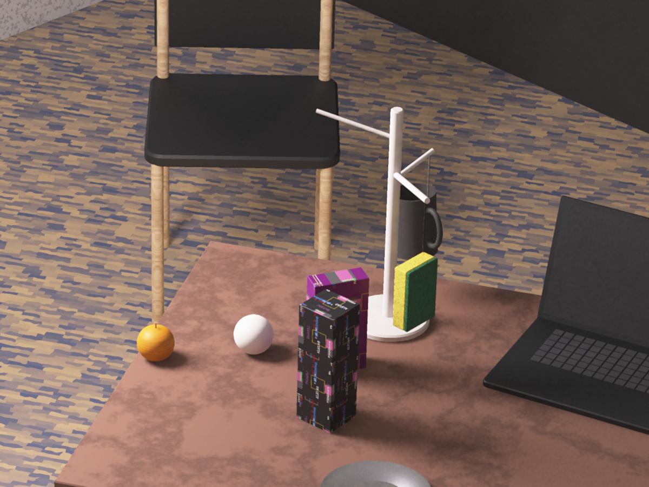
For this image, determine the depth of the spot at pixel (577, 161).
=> 7.4 m.
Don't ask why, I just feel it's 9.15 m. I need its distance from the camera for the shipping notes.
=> 7.4 m.
